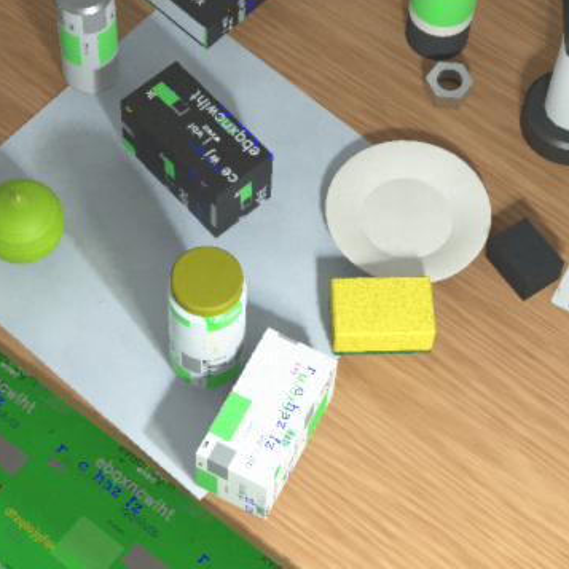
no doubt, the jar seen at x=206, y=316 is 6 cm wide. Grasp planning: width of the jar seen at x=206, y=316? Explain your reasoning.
True size = 6.0 cm, as given
Answer: 6.0 cm
